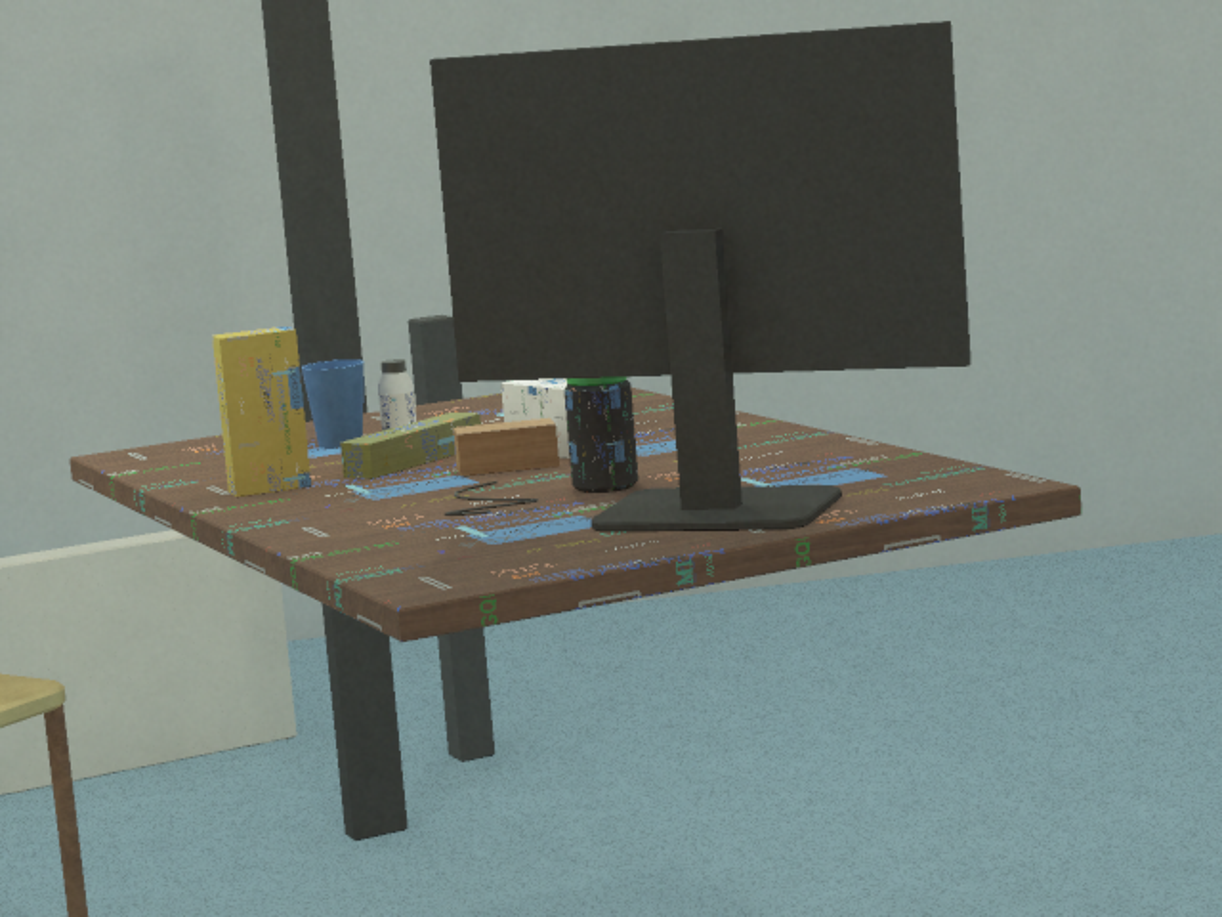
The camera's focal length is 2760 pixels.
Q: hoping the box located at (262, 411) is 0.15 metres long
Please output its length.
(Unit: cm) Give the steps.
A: Distance ~ 301.6 cm
Endpoints: (253, 332), (270, 491)
Size in pixels = sqrt((270 - 253)**2 + (491 - 332)**2) = 160 px
True size = distance * size in pixels / focal length = 301.6 * 160 / 2760 = 17.5 cm
